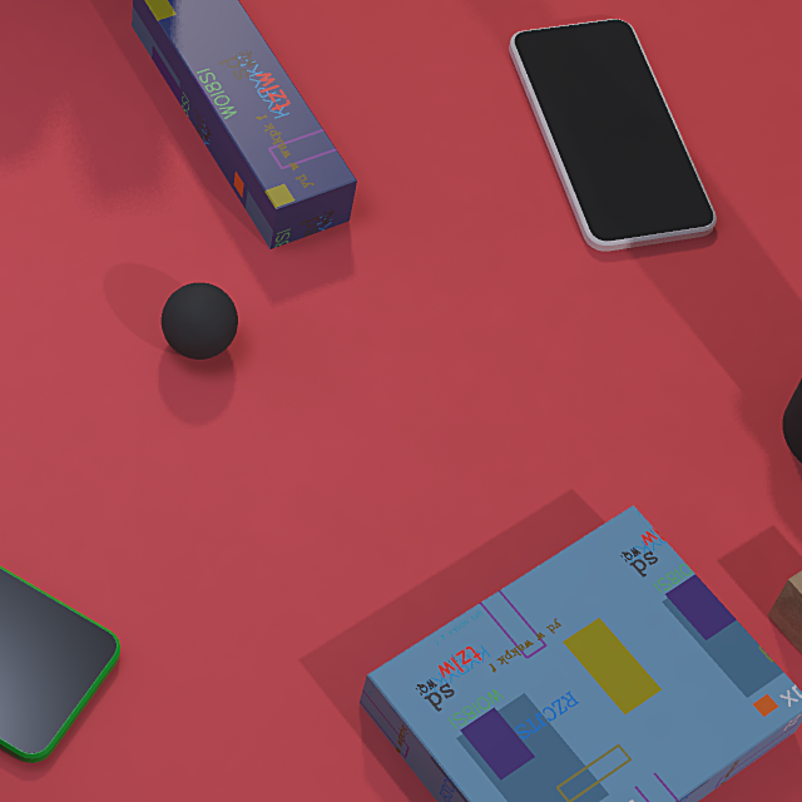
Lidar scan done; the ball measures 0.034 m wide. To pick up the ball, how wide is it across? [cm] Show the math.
Real size = 3.4 cm, as given
Answer: 3.4 cm
